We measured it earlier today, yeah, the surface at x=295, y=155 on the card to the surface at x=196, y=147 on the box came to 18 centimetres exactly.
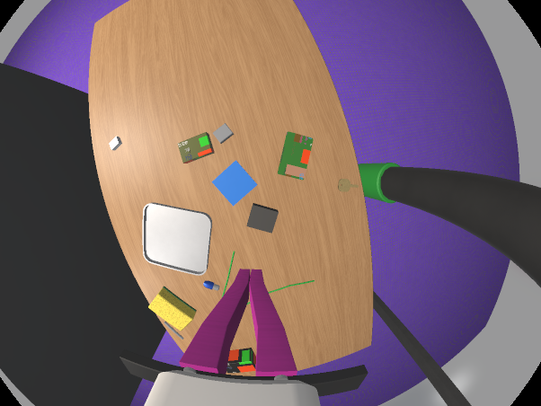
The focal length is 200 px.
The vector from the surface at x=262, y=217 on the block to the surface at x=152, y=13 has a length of 59.9 centimetres.
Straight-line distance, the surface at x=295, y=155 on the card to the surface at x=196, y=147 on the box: 18 centimetres.
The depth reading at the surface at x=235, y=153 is 34.9 centimetres.
